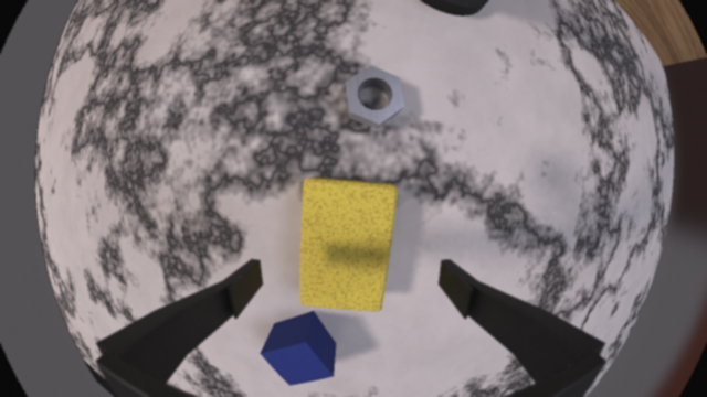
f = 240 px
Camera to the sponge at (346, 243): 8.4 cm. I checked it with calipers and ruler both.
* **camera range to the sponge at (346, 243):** 8.4 cm.
